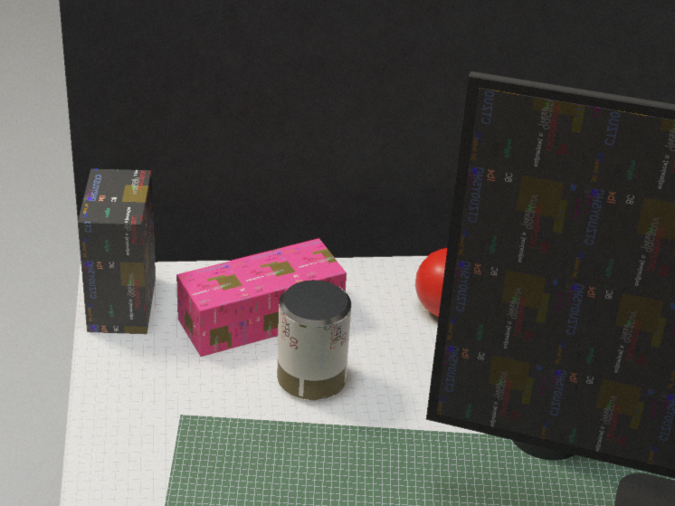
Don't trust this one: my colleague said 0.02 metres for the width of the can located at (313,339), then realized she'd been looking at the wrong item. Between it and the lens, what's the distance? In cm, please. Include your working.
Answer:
Actual size ≈ 7.2 cm
Opposite edges: (278, 339), (348, 341)
Size in pixels = √((348 − 278)² + (341 − 339)²) = 70 px
Focal length ≈ 1320 px
Distance from the camera = focal length × actual size ÷ size in pixels = 1320 × 7.2 ÷ 70 = 135.8 cm
